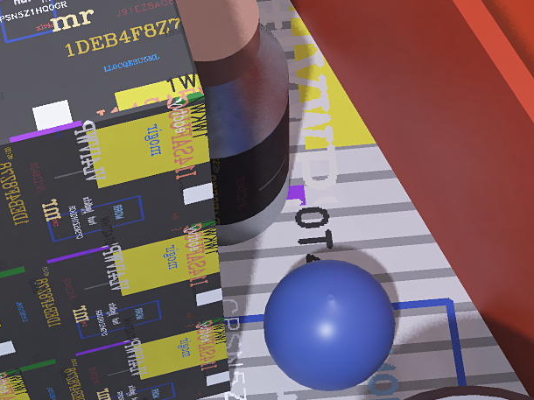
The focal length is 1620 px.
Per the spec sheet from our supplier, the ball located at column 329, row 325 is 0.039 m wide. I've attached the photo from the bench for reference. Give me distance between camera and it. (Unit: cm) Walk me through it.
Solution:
Physical size = 3.9 cm (from the question)
Endpoints: (263, 325), (395, 325)
Apparent size = 395 - 263 = 132 px
Distance from the camera = focal length * physical size / apparent size = 1620 * 3.9 / 132 = 47.9 cm
